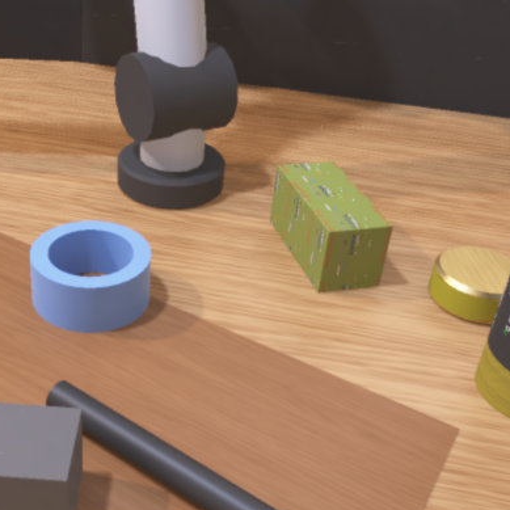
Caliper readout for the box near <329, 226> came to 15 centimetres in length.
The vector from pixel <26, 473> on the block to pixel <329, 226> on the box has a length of 36.2 centimetres.
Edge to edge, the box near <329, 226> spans 8.9 centimetres.
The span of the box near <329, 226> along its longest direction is 15 centimetres.
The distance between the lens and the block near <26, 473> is 45.6 centimetres.
